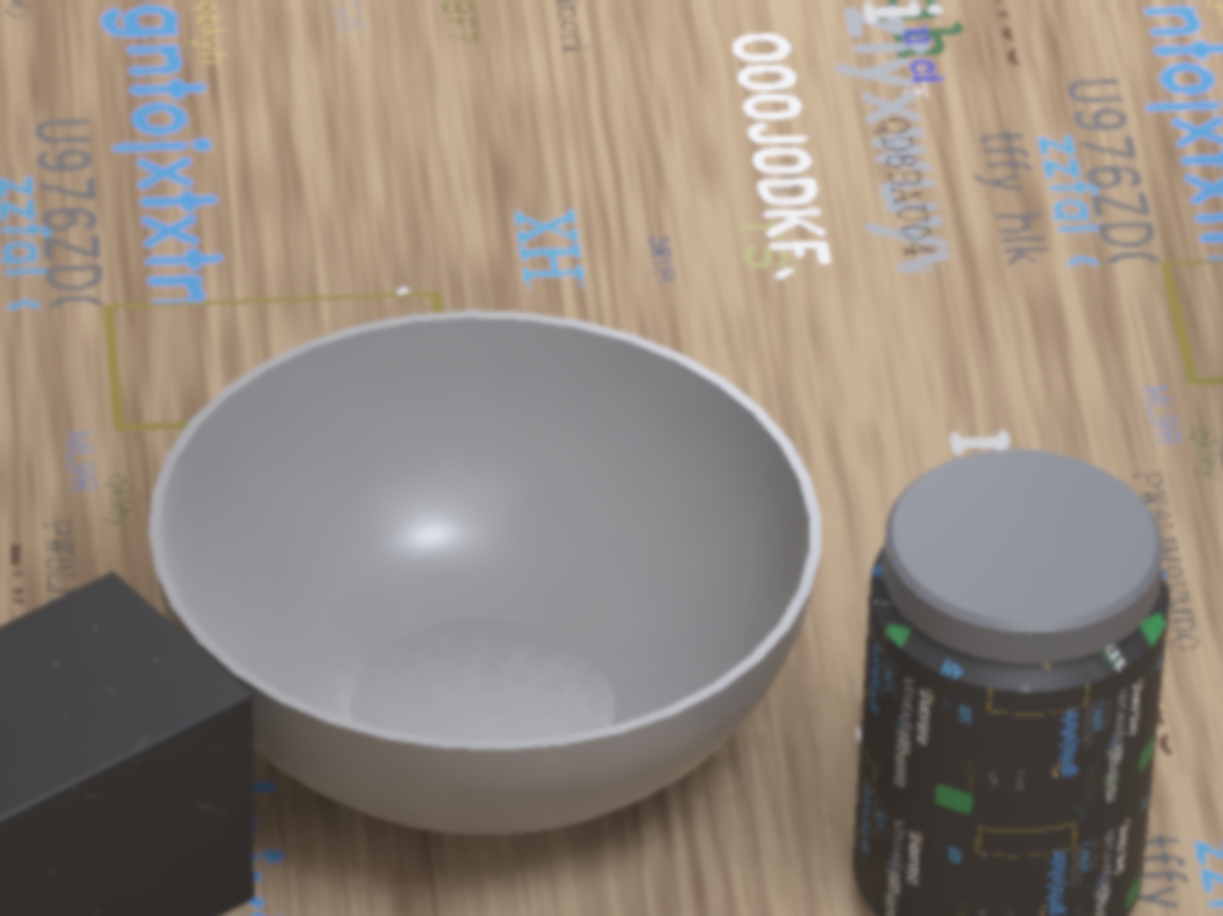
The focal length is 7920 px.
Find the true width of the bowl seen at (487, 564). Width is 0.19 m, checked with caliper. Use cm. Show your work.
Physical size ≈ 19.0 cm (from the question)
There's nothing to calculate: the width is 19.0 cm.
